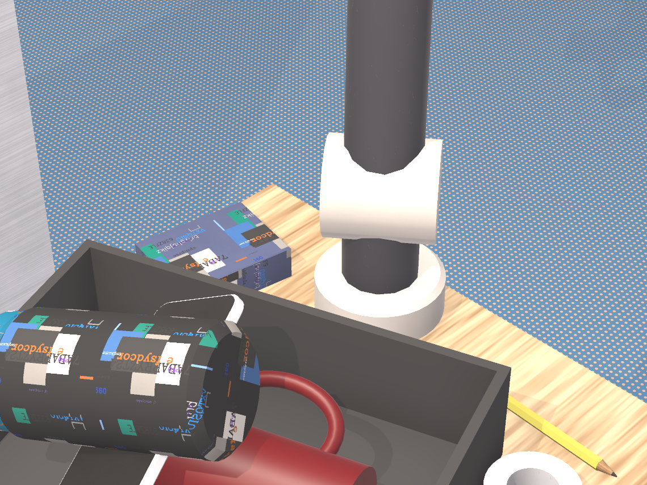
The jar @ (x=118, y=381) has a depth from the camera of 77.8 centimetres.
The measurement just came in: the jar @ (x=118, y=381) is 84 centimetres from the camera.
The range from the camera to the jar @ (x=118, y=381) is 84 centimetres.
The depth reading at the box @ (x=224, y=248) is 112.3 centimetres.
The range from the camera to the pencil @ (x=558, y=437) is 99.2 centimetres.
